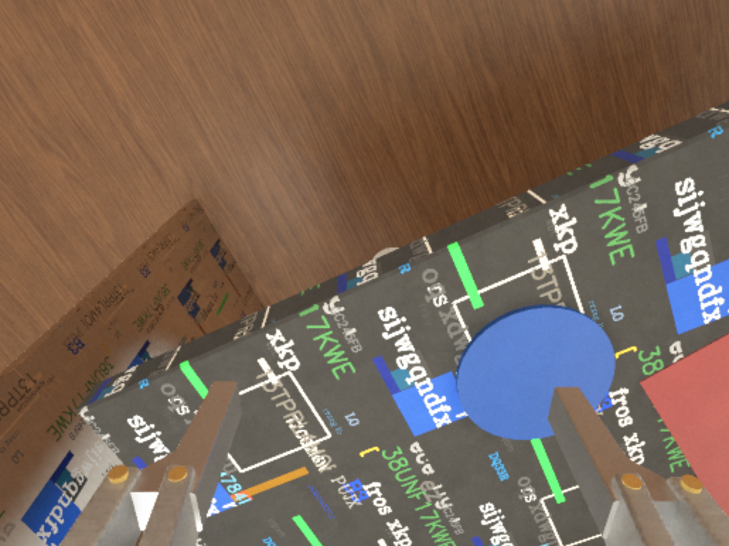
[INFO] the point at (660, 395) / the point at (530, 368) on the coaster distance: 3.4 inches
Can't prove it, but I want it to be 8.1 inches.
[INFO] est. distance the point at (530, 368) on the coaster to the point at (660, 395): 3.4 inches
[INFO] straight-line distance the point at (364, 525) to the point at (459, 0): 29.3 inches
